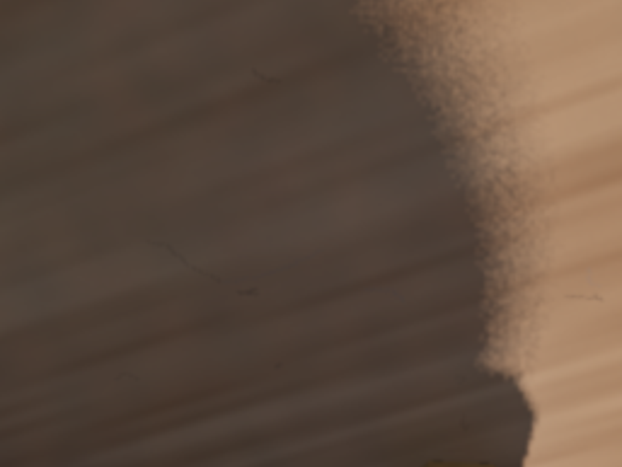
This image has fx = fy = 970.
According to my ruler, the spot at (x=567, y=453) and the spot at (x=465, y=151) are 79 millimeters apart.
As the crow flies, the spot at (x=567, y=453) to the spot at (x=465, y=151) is 79 millimeters.
